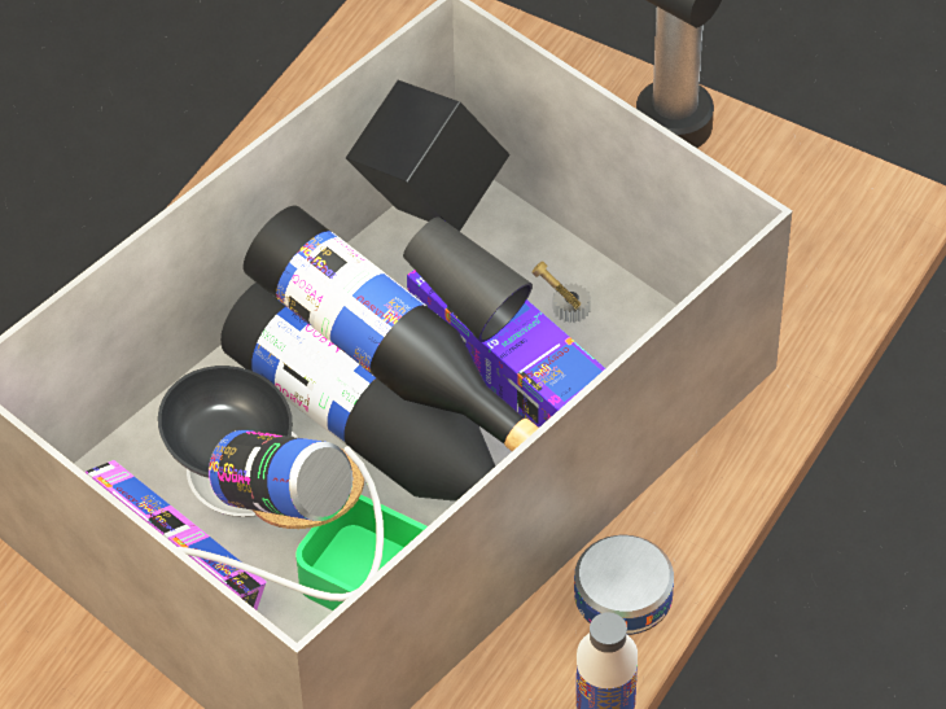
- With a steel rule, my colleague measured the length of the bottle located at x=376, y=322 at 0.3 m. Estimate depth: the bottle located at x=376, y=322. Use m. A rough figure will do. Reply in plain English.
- 2.6 m.
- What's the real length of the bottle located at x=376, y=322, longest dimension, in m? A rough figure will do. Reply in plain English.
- Using the given value, 0.3 m.
